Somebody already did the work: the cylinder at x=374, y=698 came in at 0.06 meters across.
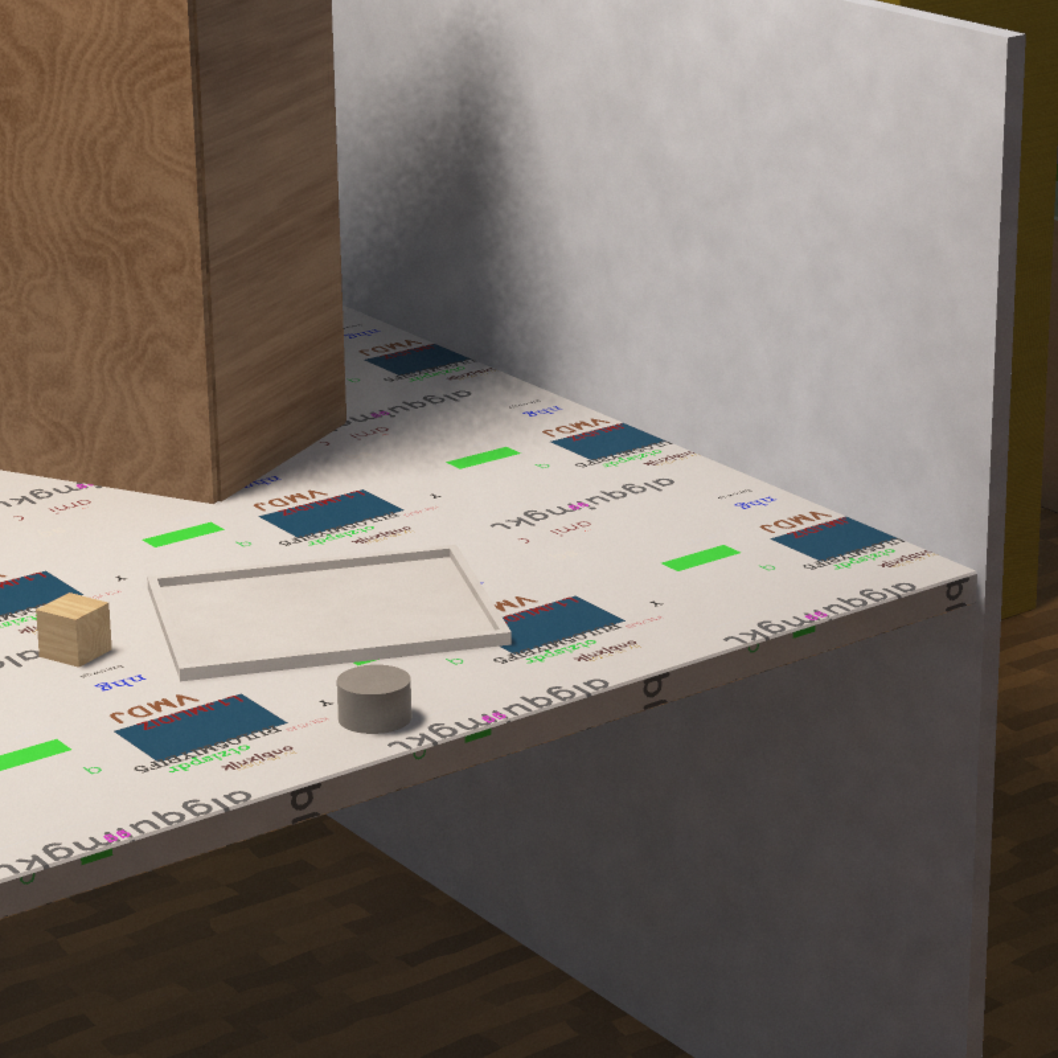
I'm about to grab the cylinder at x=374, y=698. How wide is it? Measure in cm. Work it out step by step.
Real size: about 6.0 cm (your figure)
Answer: 6.0 cm
